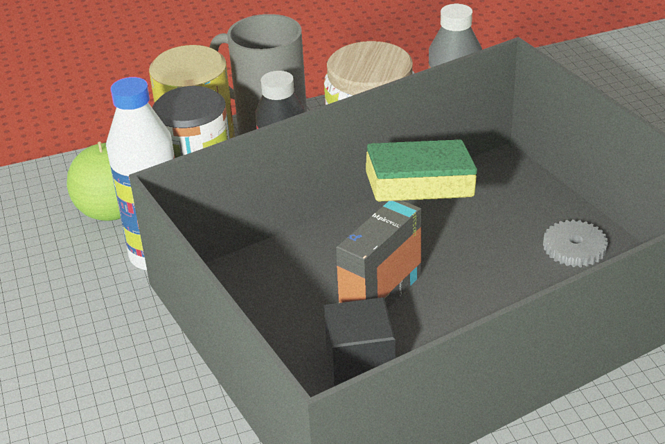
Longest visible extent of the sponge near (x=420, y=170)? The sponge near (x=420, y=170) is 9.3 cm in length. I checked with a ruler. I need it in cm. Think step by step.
Actual span ≈ 9.3 cm, as given
Answer: 9.3 cm
